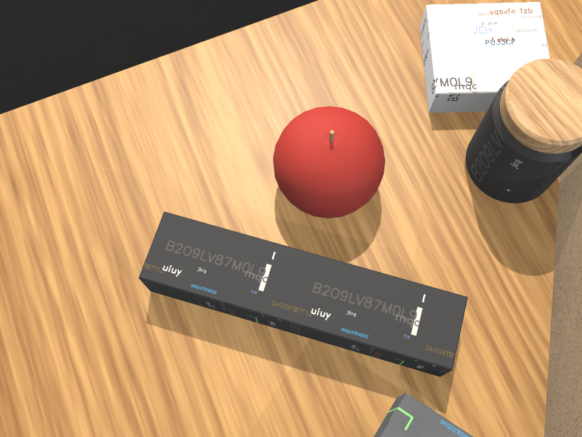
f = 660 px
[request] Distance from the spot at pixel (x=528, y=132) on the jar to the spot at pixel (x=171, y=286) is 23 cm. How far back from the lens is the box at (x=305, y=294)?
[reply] approximately 40 cm
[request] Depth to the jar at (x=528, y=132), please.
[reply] approximately 38 cm
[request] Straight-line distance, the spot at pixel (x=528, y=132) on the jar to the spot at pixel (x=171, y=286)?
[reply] 23 cm
